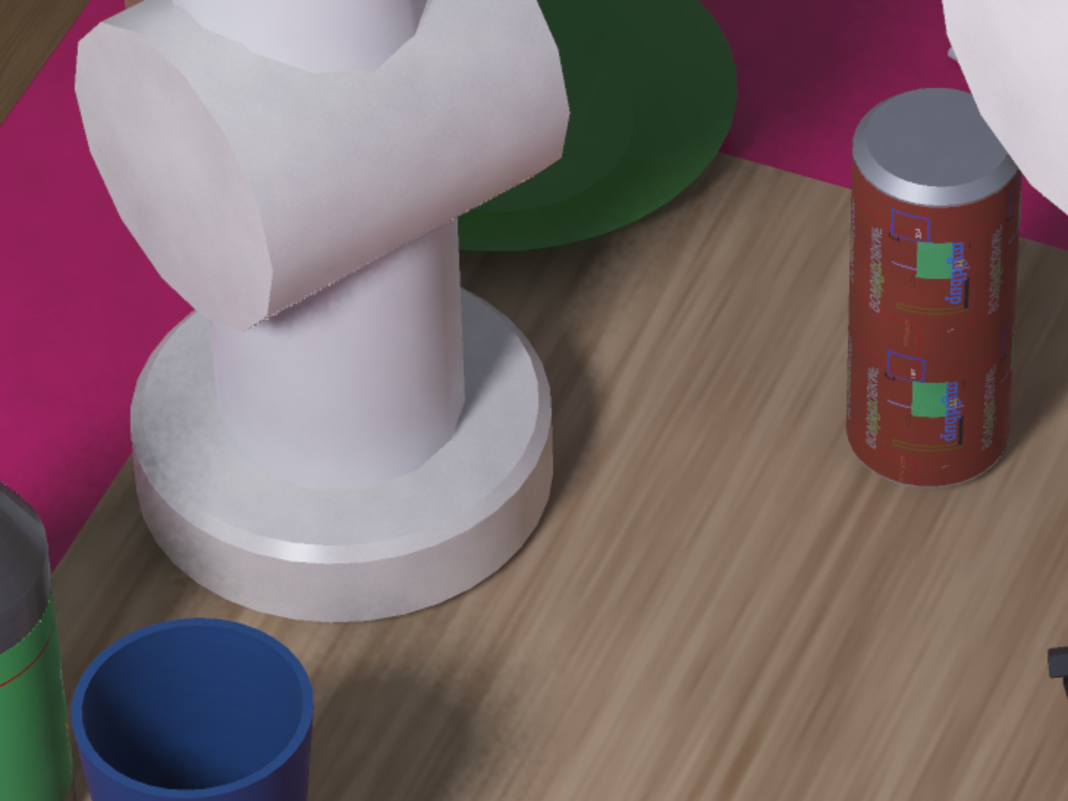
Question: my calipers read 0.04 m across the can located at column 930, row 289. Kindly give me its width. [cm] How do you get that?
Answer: True size = 4.0 cm (as stated)
No estimate is needed, so the answer is 4.0 cm.
